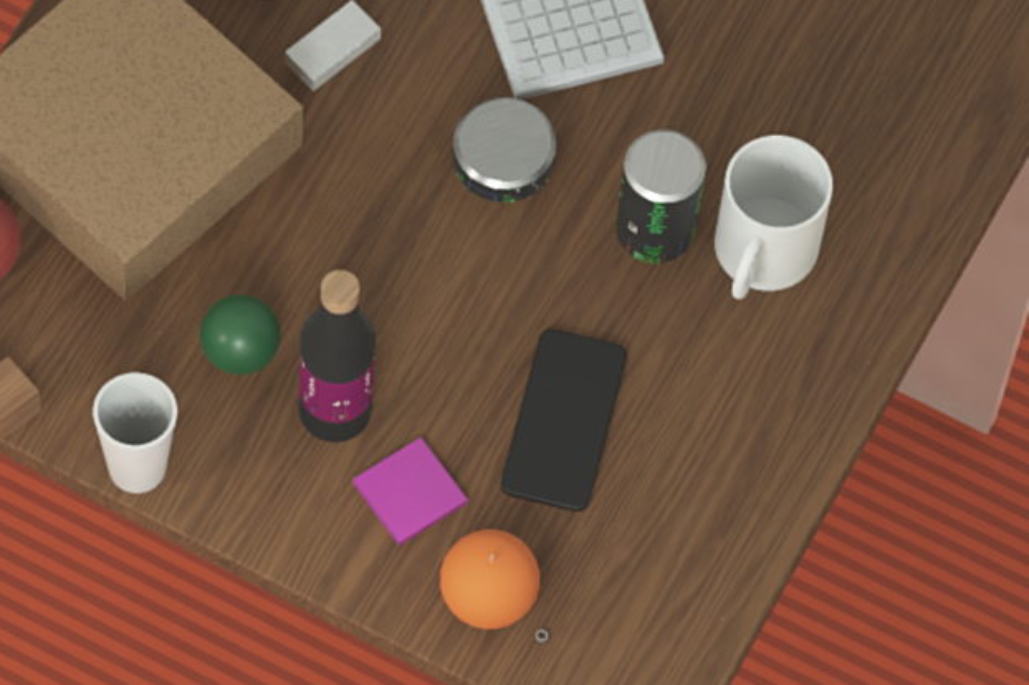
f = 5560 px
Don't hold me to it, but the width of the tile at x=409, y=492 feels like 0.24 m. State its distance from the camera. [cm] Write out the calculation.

Real size: about 6.7 cm
Endpoints: (375, 512), (444, 469)
Apparent size = sqrt((444 - 375)^2 + (512 - 469)^2) = 81 px
Depth = focal length * real size / apparent size = 5560 * 6.7 / 81 = 459.9 cm
